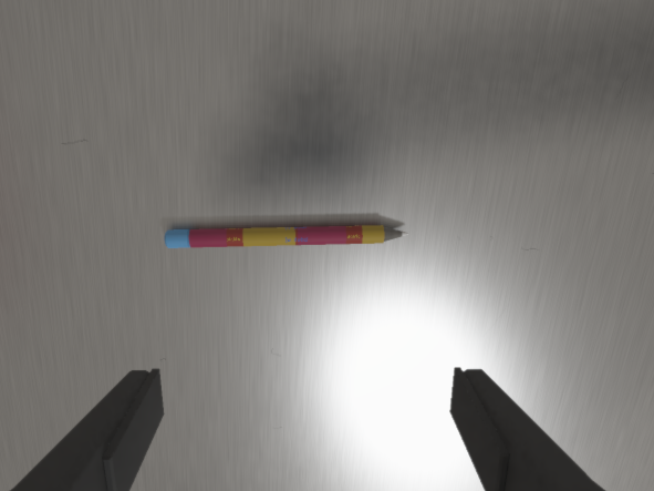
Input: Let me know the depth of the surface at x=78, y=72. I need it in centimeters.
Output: It's roughly 22.2 cm from the lens.
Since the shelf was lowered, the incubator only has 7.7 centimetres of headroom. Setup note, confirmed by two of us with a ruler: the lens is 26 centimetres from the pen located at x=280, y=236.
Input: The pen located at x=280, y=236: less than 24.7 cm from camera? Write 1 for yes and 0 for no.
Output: 0
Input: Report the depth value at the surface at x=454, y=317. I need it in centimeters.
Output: The camera is 29.2 cm from the surface at x=454, y=317.
